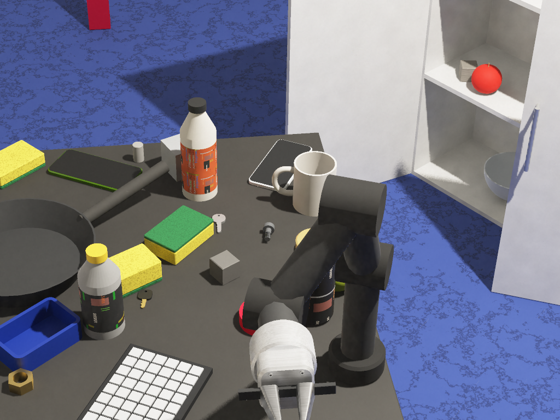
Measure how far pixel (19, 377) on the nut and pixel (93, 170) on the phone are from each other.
0.5 meters
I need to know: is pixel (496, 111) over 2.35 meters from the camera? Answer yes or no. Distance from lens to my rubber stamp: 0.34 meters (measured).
Yes
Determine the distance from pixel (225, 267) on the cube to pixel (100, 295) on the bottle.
0.22 meters
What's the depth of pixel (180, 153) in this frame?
1.95 meters
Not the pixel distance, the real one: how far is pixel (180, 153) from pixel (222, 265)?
0.28 meters
